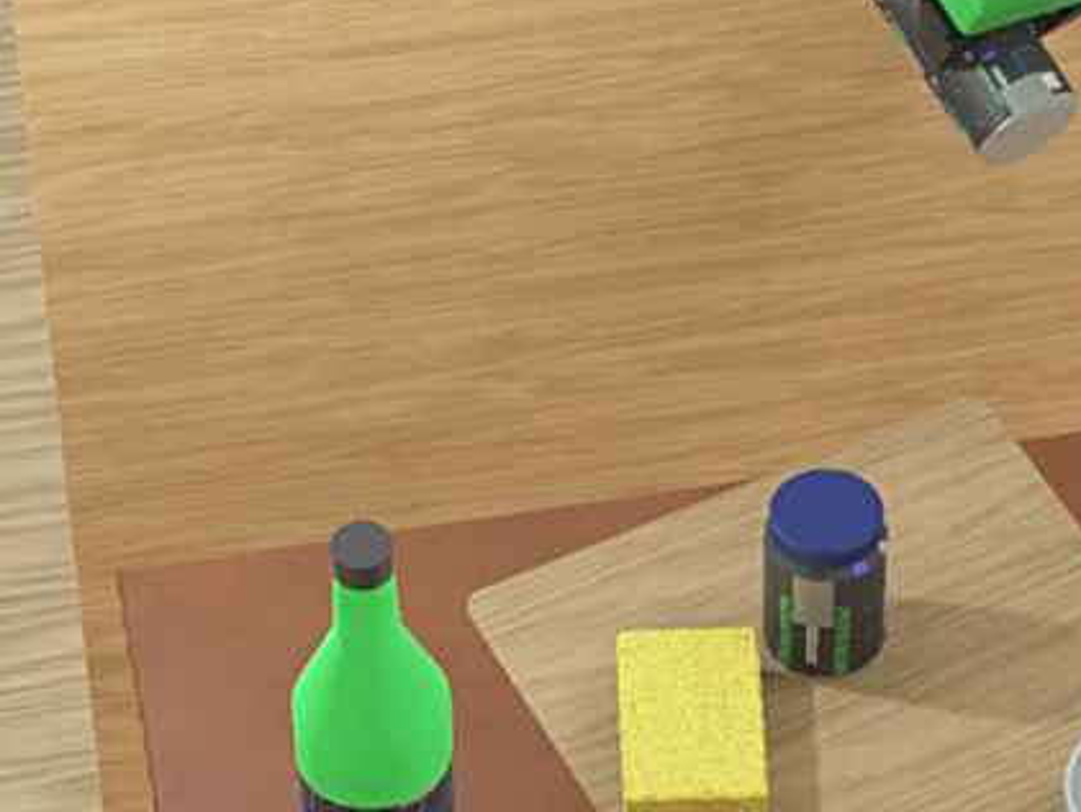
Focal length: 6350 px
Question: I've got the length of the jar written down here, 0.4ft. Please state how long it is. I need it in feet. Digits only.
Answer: 0.4

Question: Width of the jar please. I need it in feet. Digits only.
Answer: 0.2

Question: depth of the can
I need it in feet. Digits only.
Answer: 12.4

